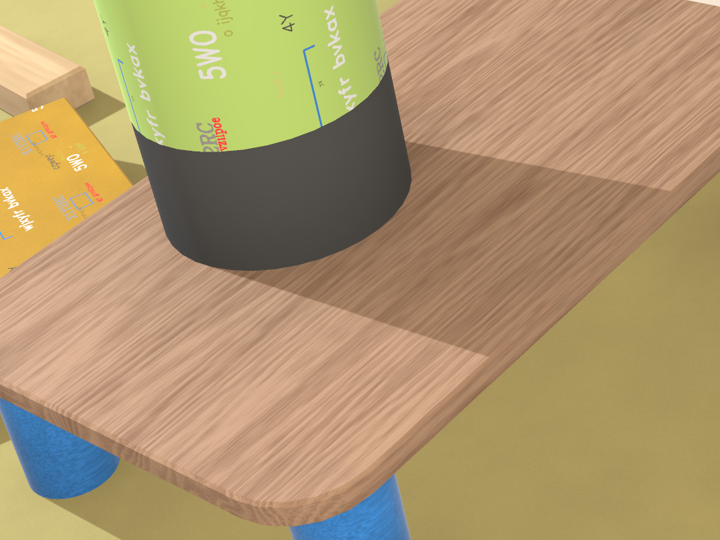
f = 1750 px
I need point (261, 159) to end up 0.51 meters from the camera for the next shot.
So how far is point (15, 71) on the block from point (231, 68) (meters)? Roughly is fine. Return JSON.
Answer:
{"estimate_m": 0.3}
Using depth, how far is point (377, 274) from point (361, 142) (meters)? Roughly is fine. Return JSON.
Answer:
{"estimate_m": 0.04}
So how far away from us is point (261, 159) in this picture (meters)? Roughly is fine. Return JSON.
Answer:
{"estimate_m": 0.47}
